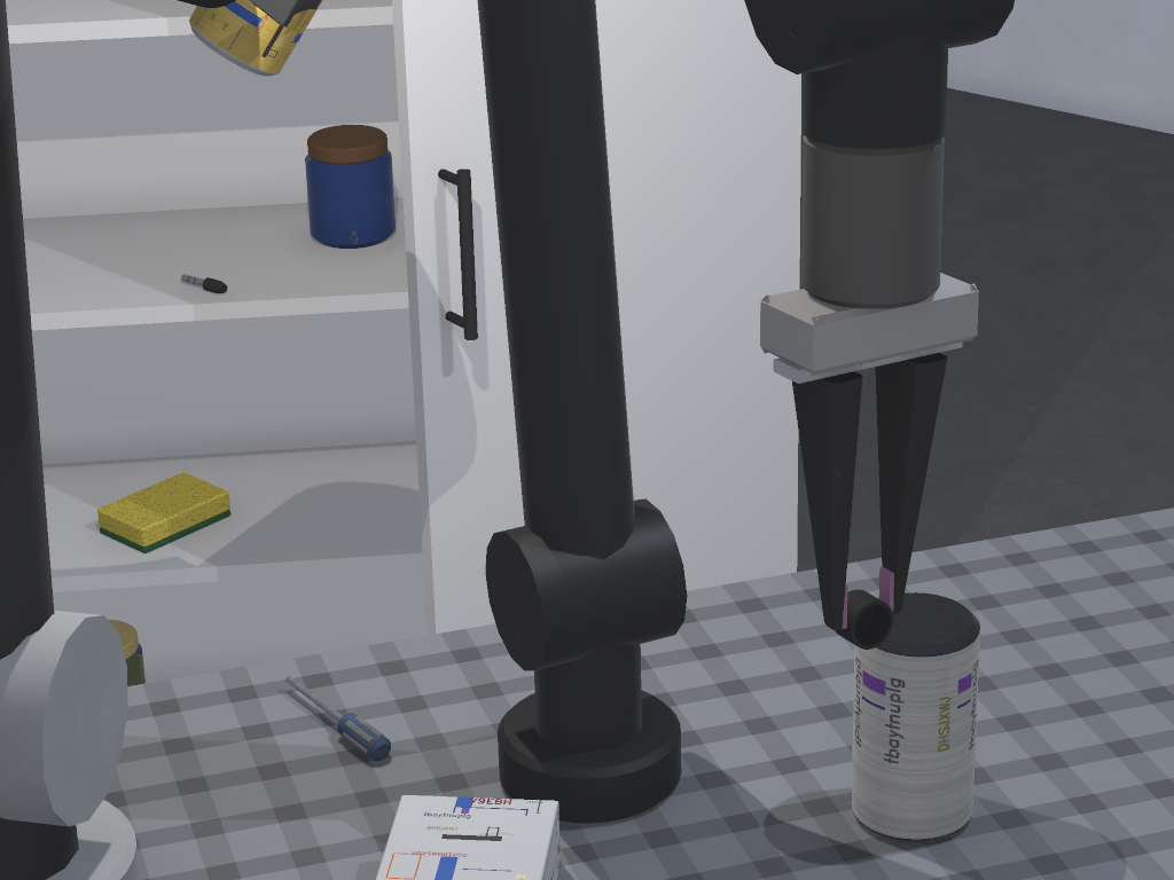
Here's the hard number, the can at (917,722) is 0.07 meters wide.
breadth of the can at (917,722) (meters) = 0.07
